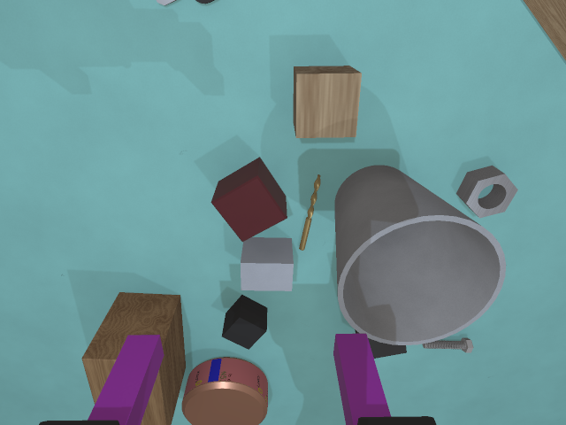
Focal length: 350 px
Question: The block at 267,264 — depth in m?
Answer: 0.261

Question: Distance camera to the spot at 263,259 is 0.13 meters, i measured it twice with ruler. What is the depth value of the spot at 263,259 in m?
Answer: 0.13

